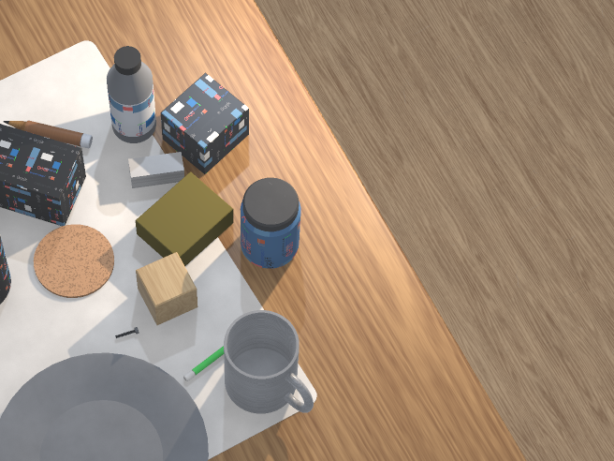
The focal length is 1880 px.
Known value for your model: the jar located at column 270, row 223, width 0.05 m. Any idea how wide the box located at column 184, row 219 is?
0.07 m.
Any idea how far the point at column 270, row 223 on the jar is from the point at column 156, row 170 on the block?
0.14 m.
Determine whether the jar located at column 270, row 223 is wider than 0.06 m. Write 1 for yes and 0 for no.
0
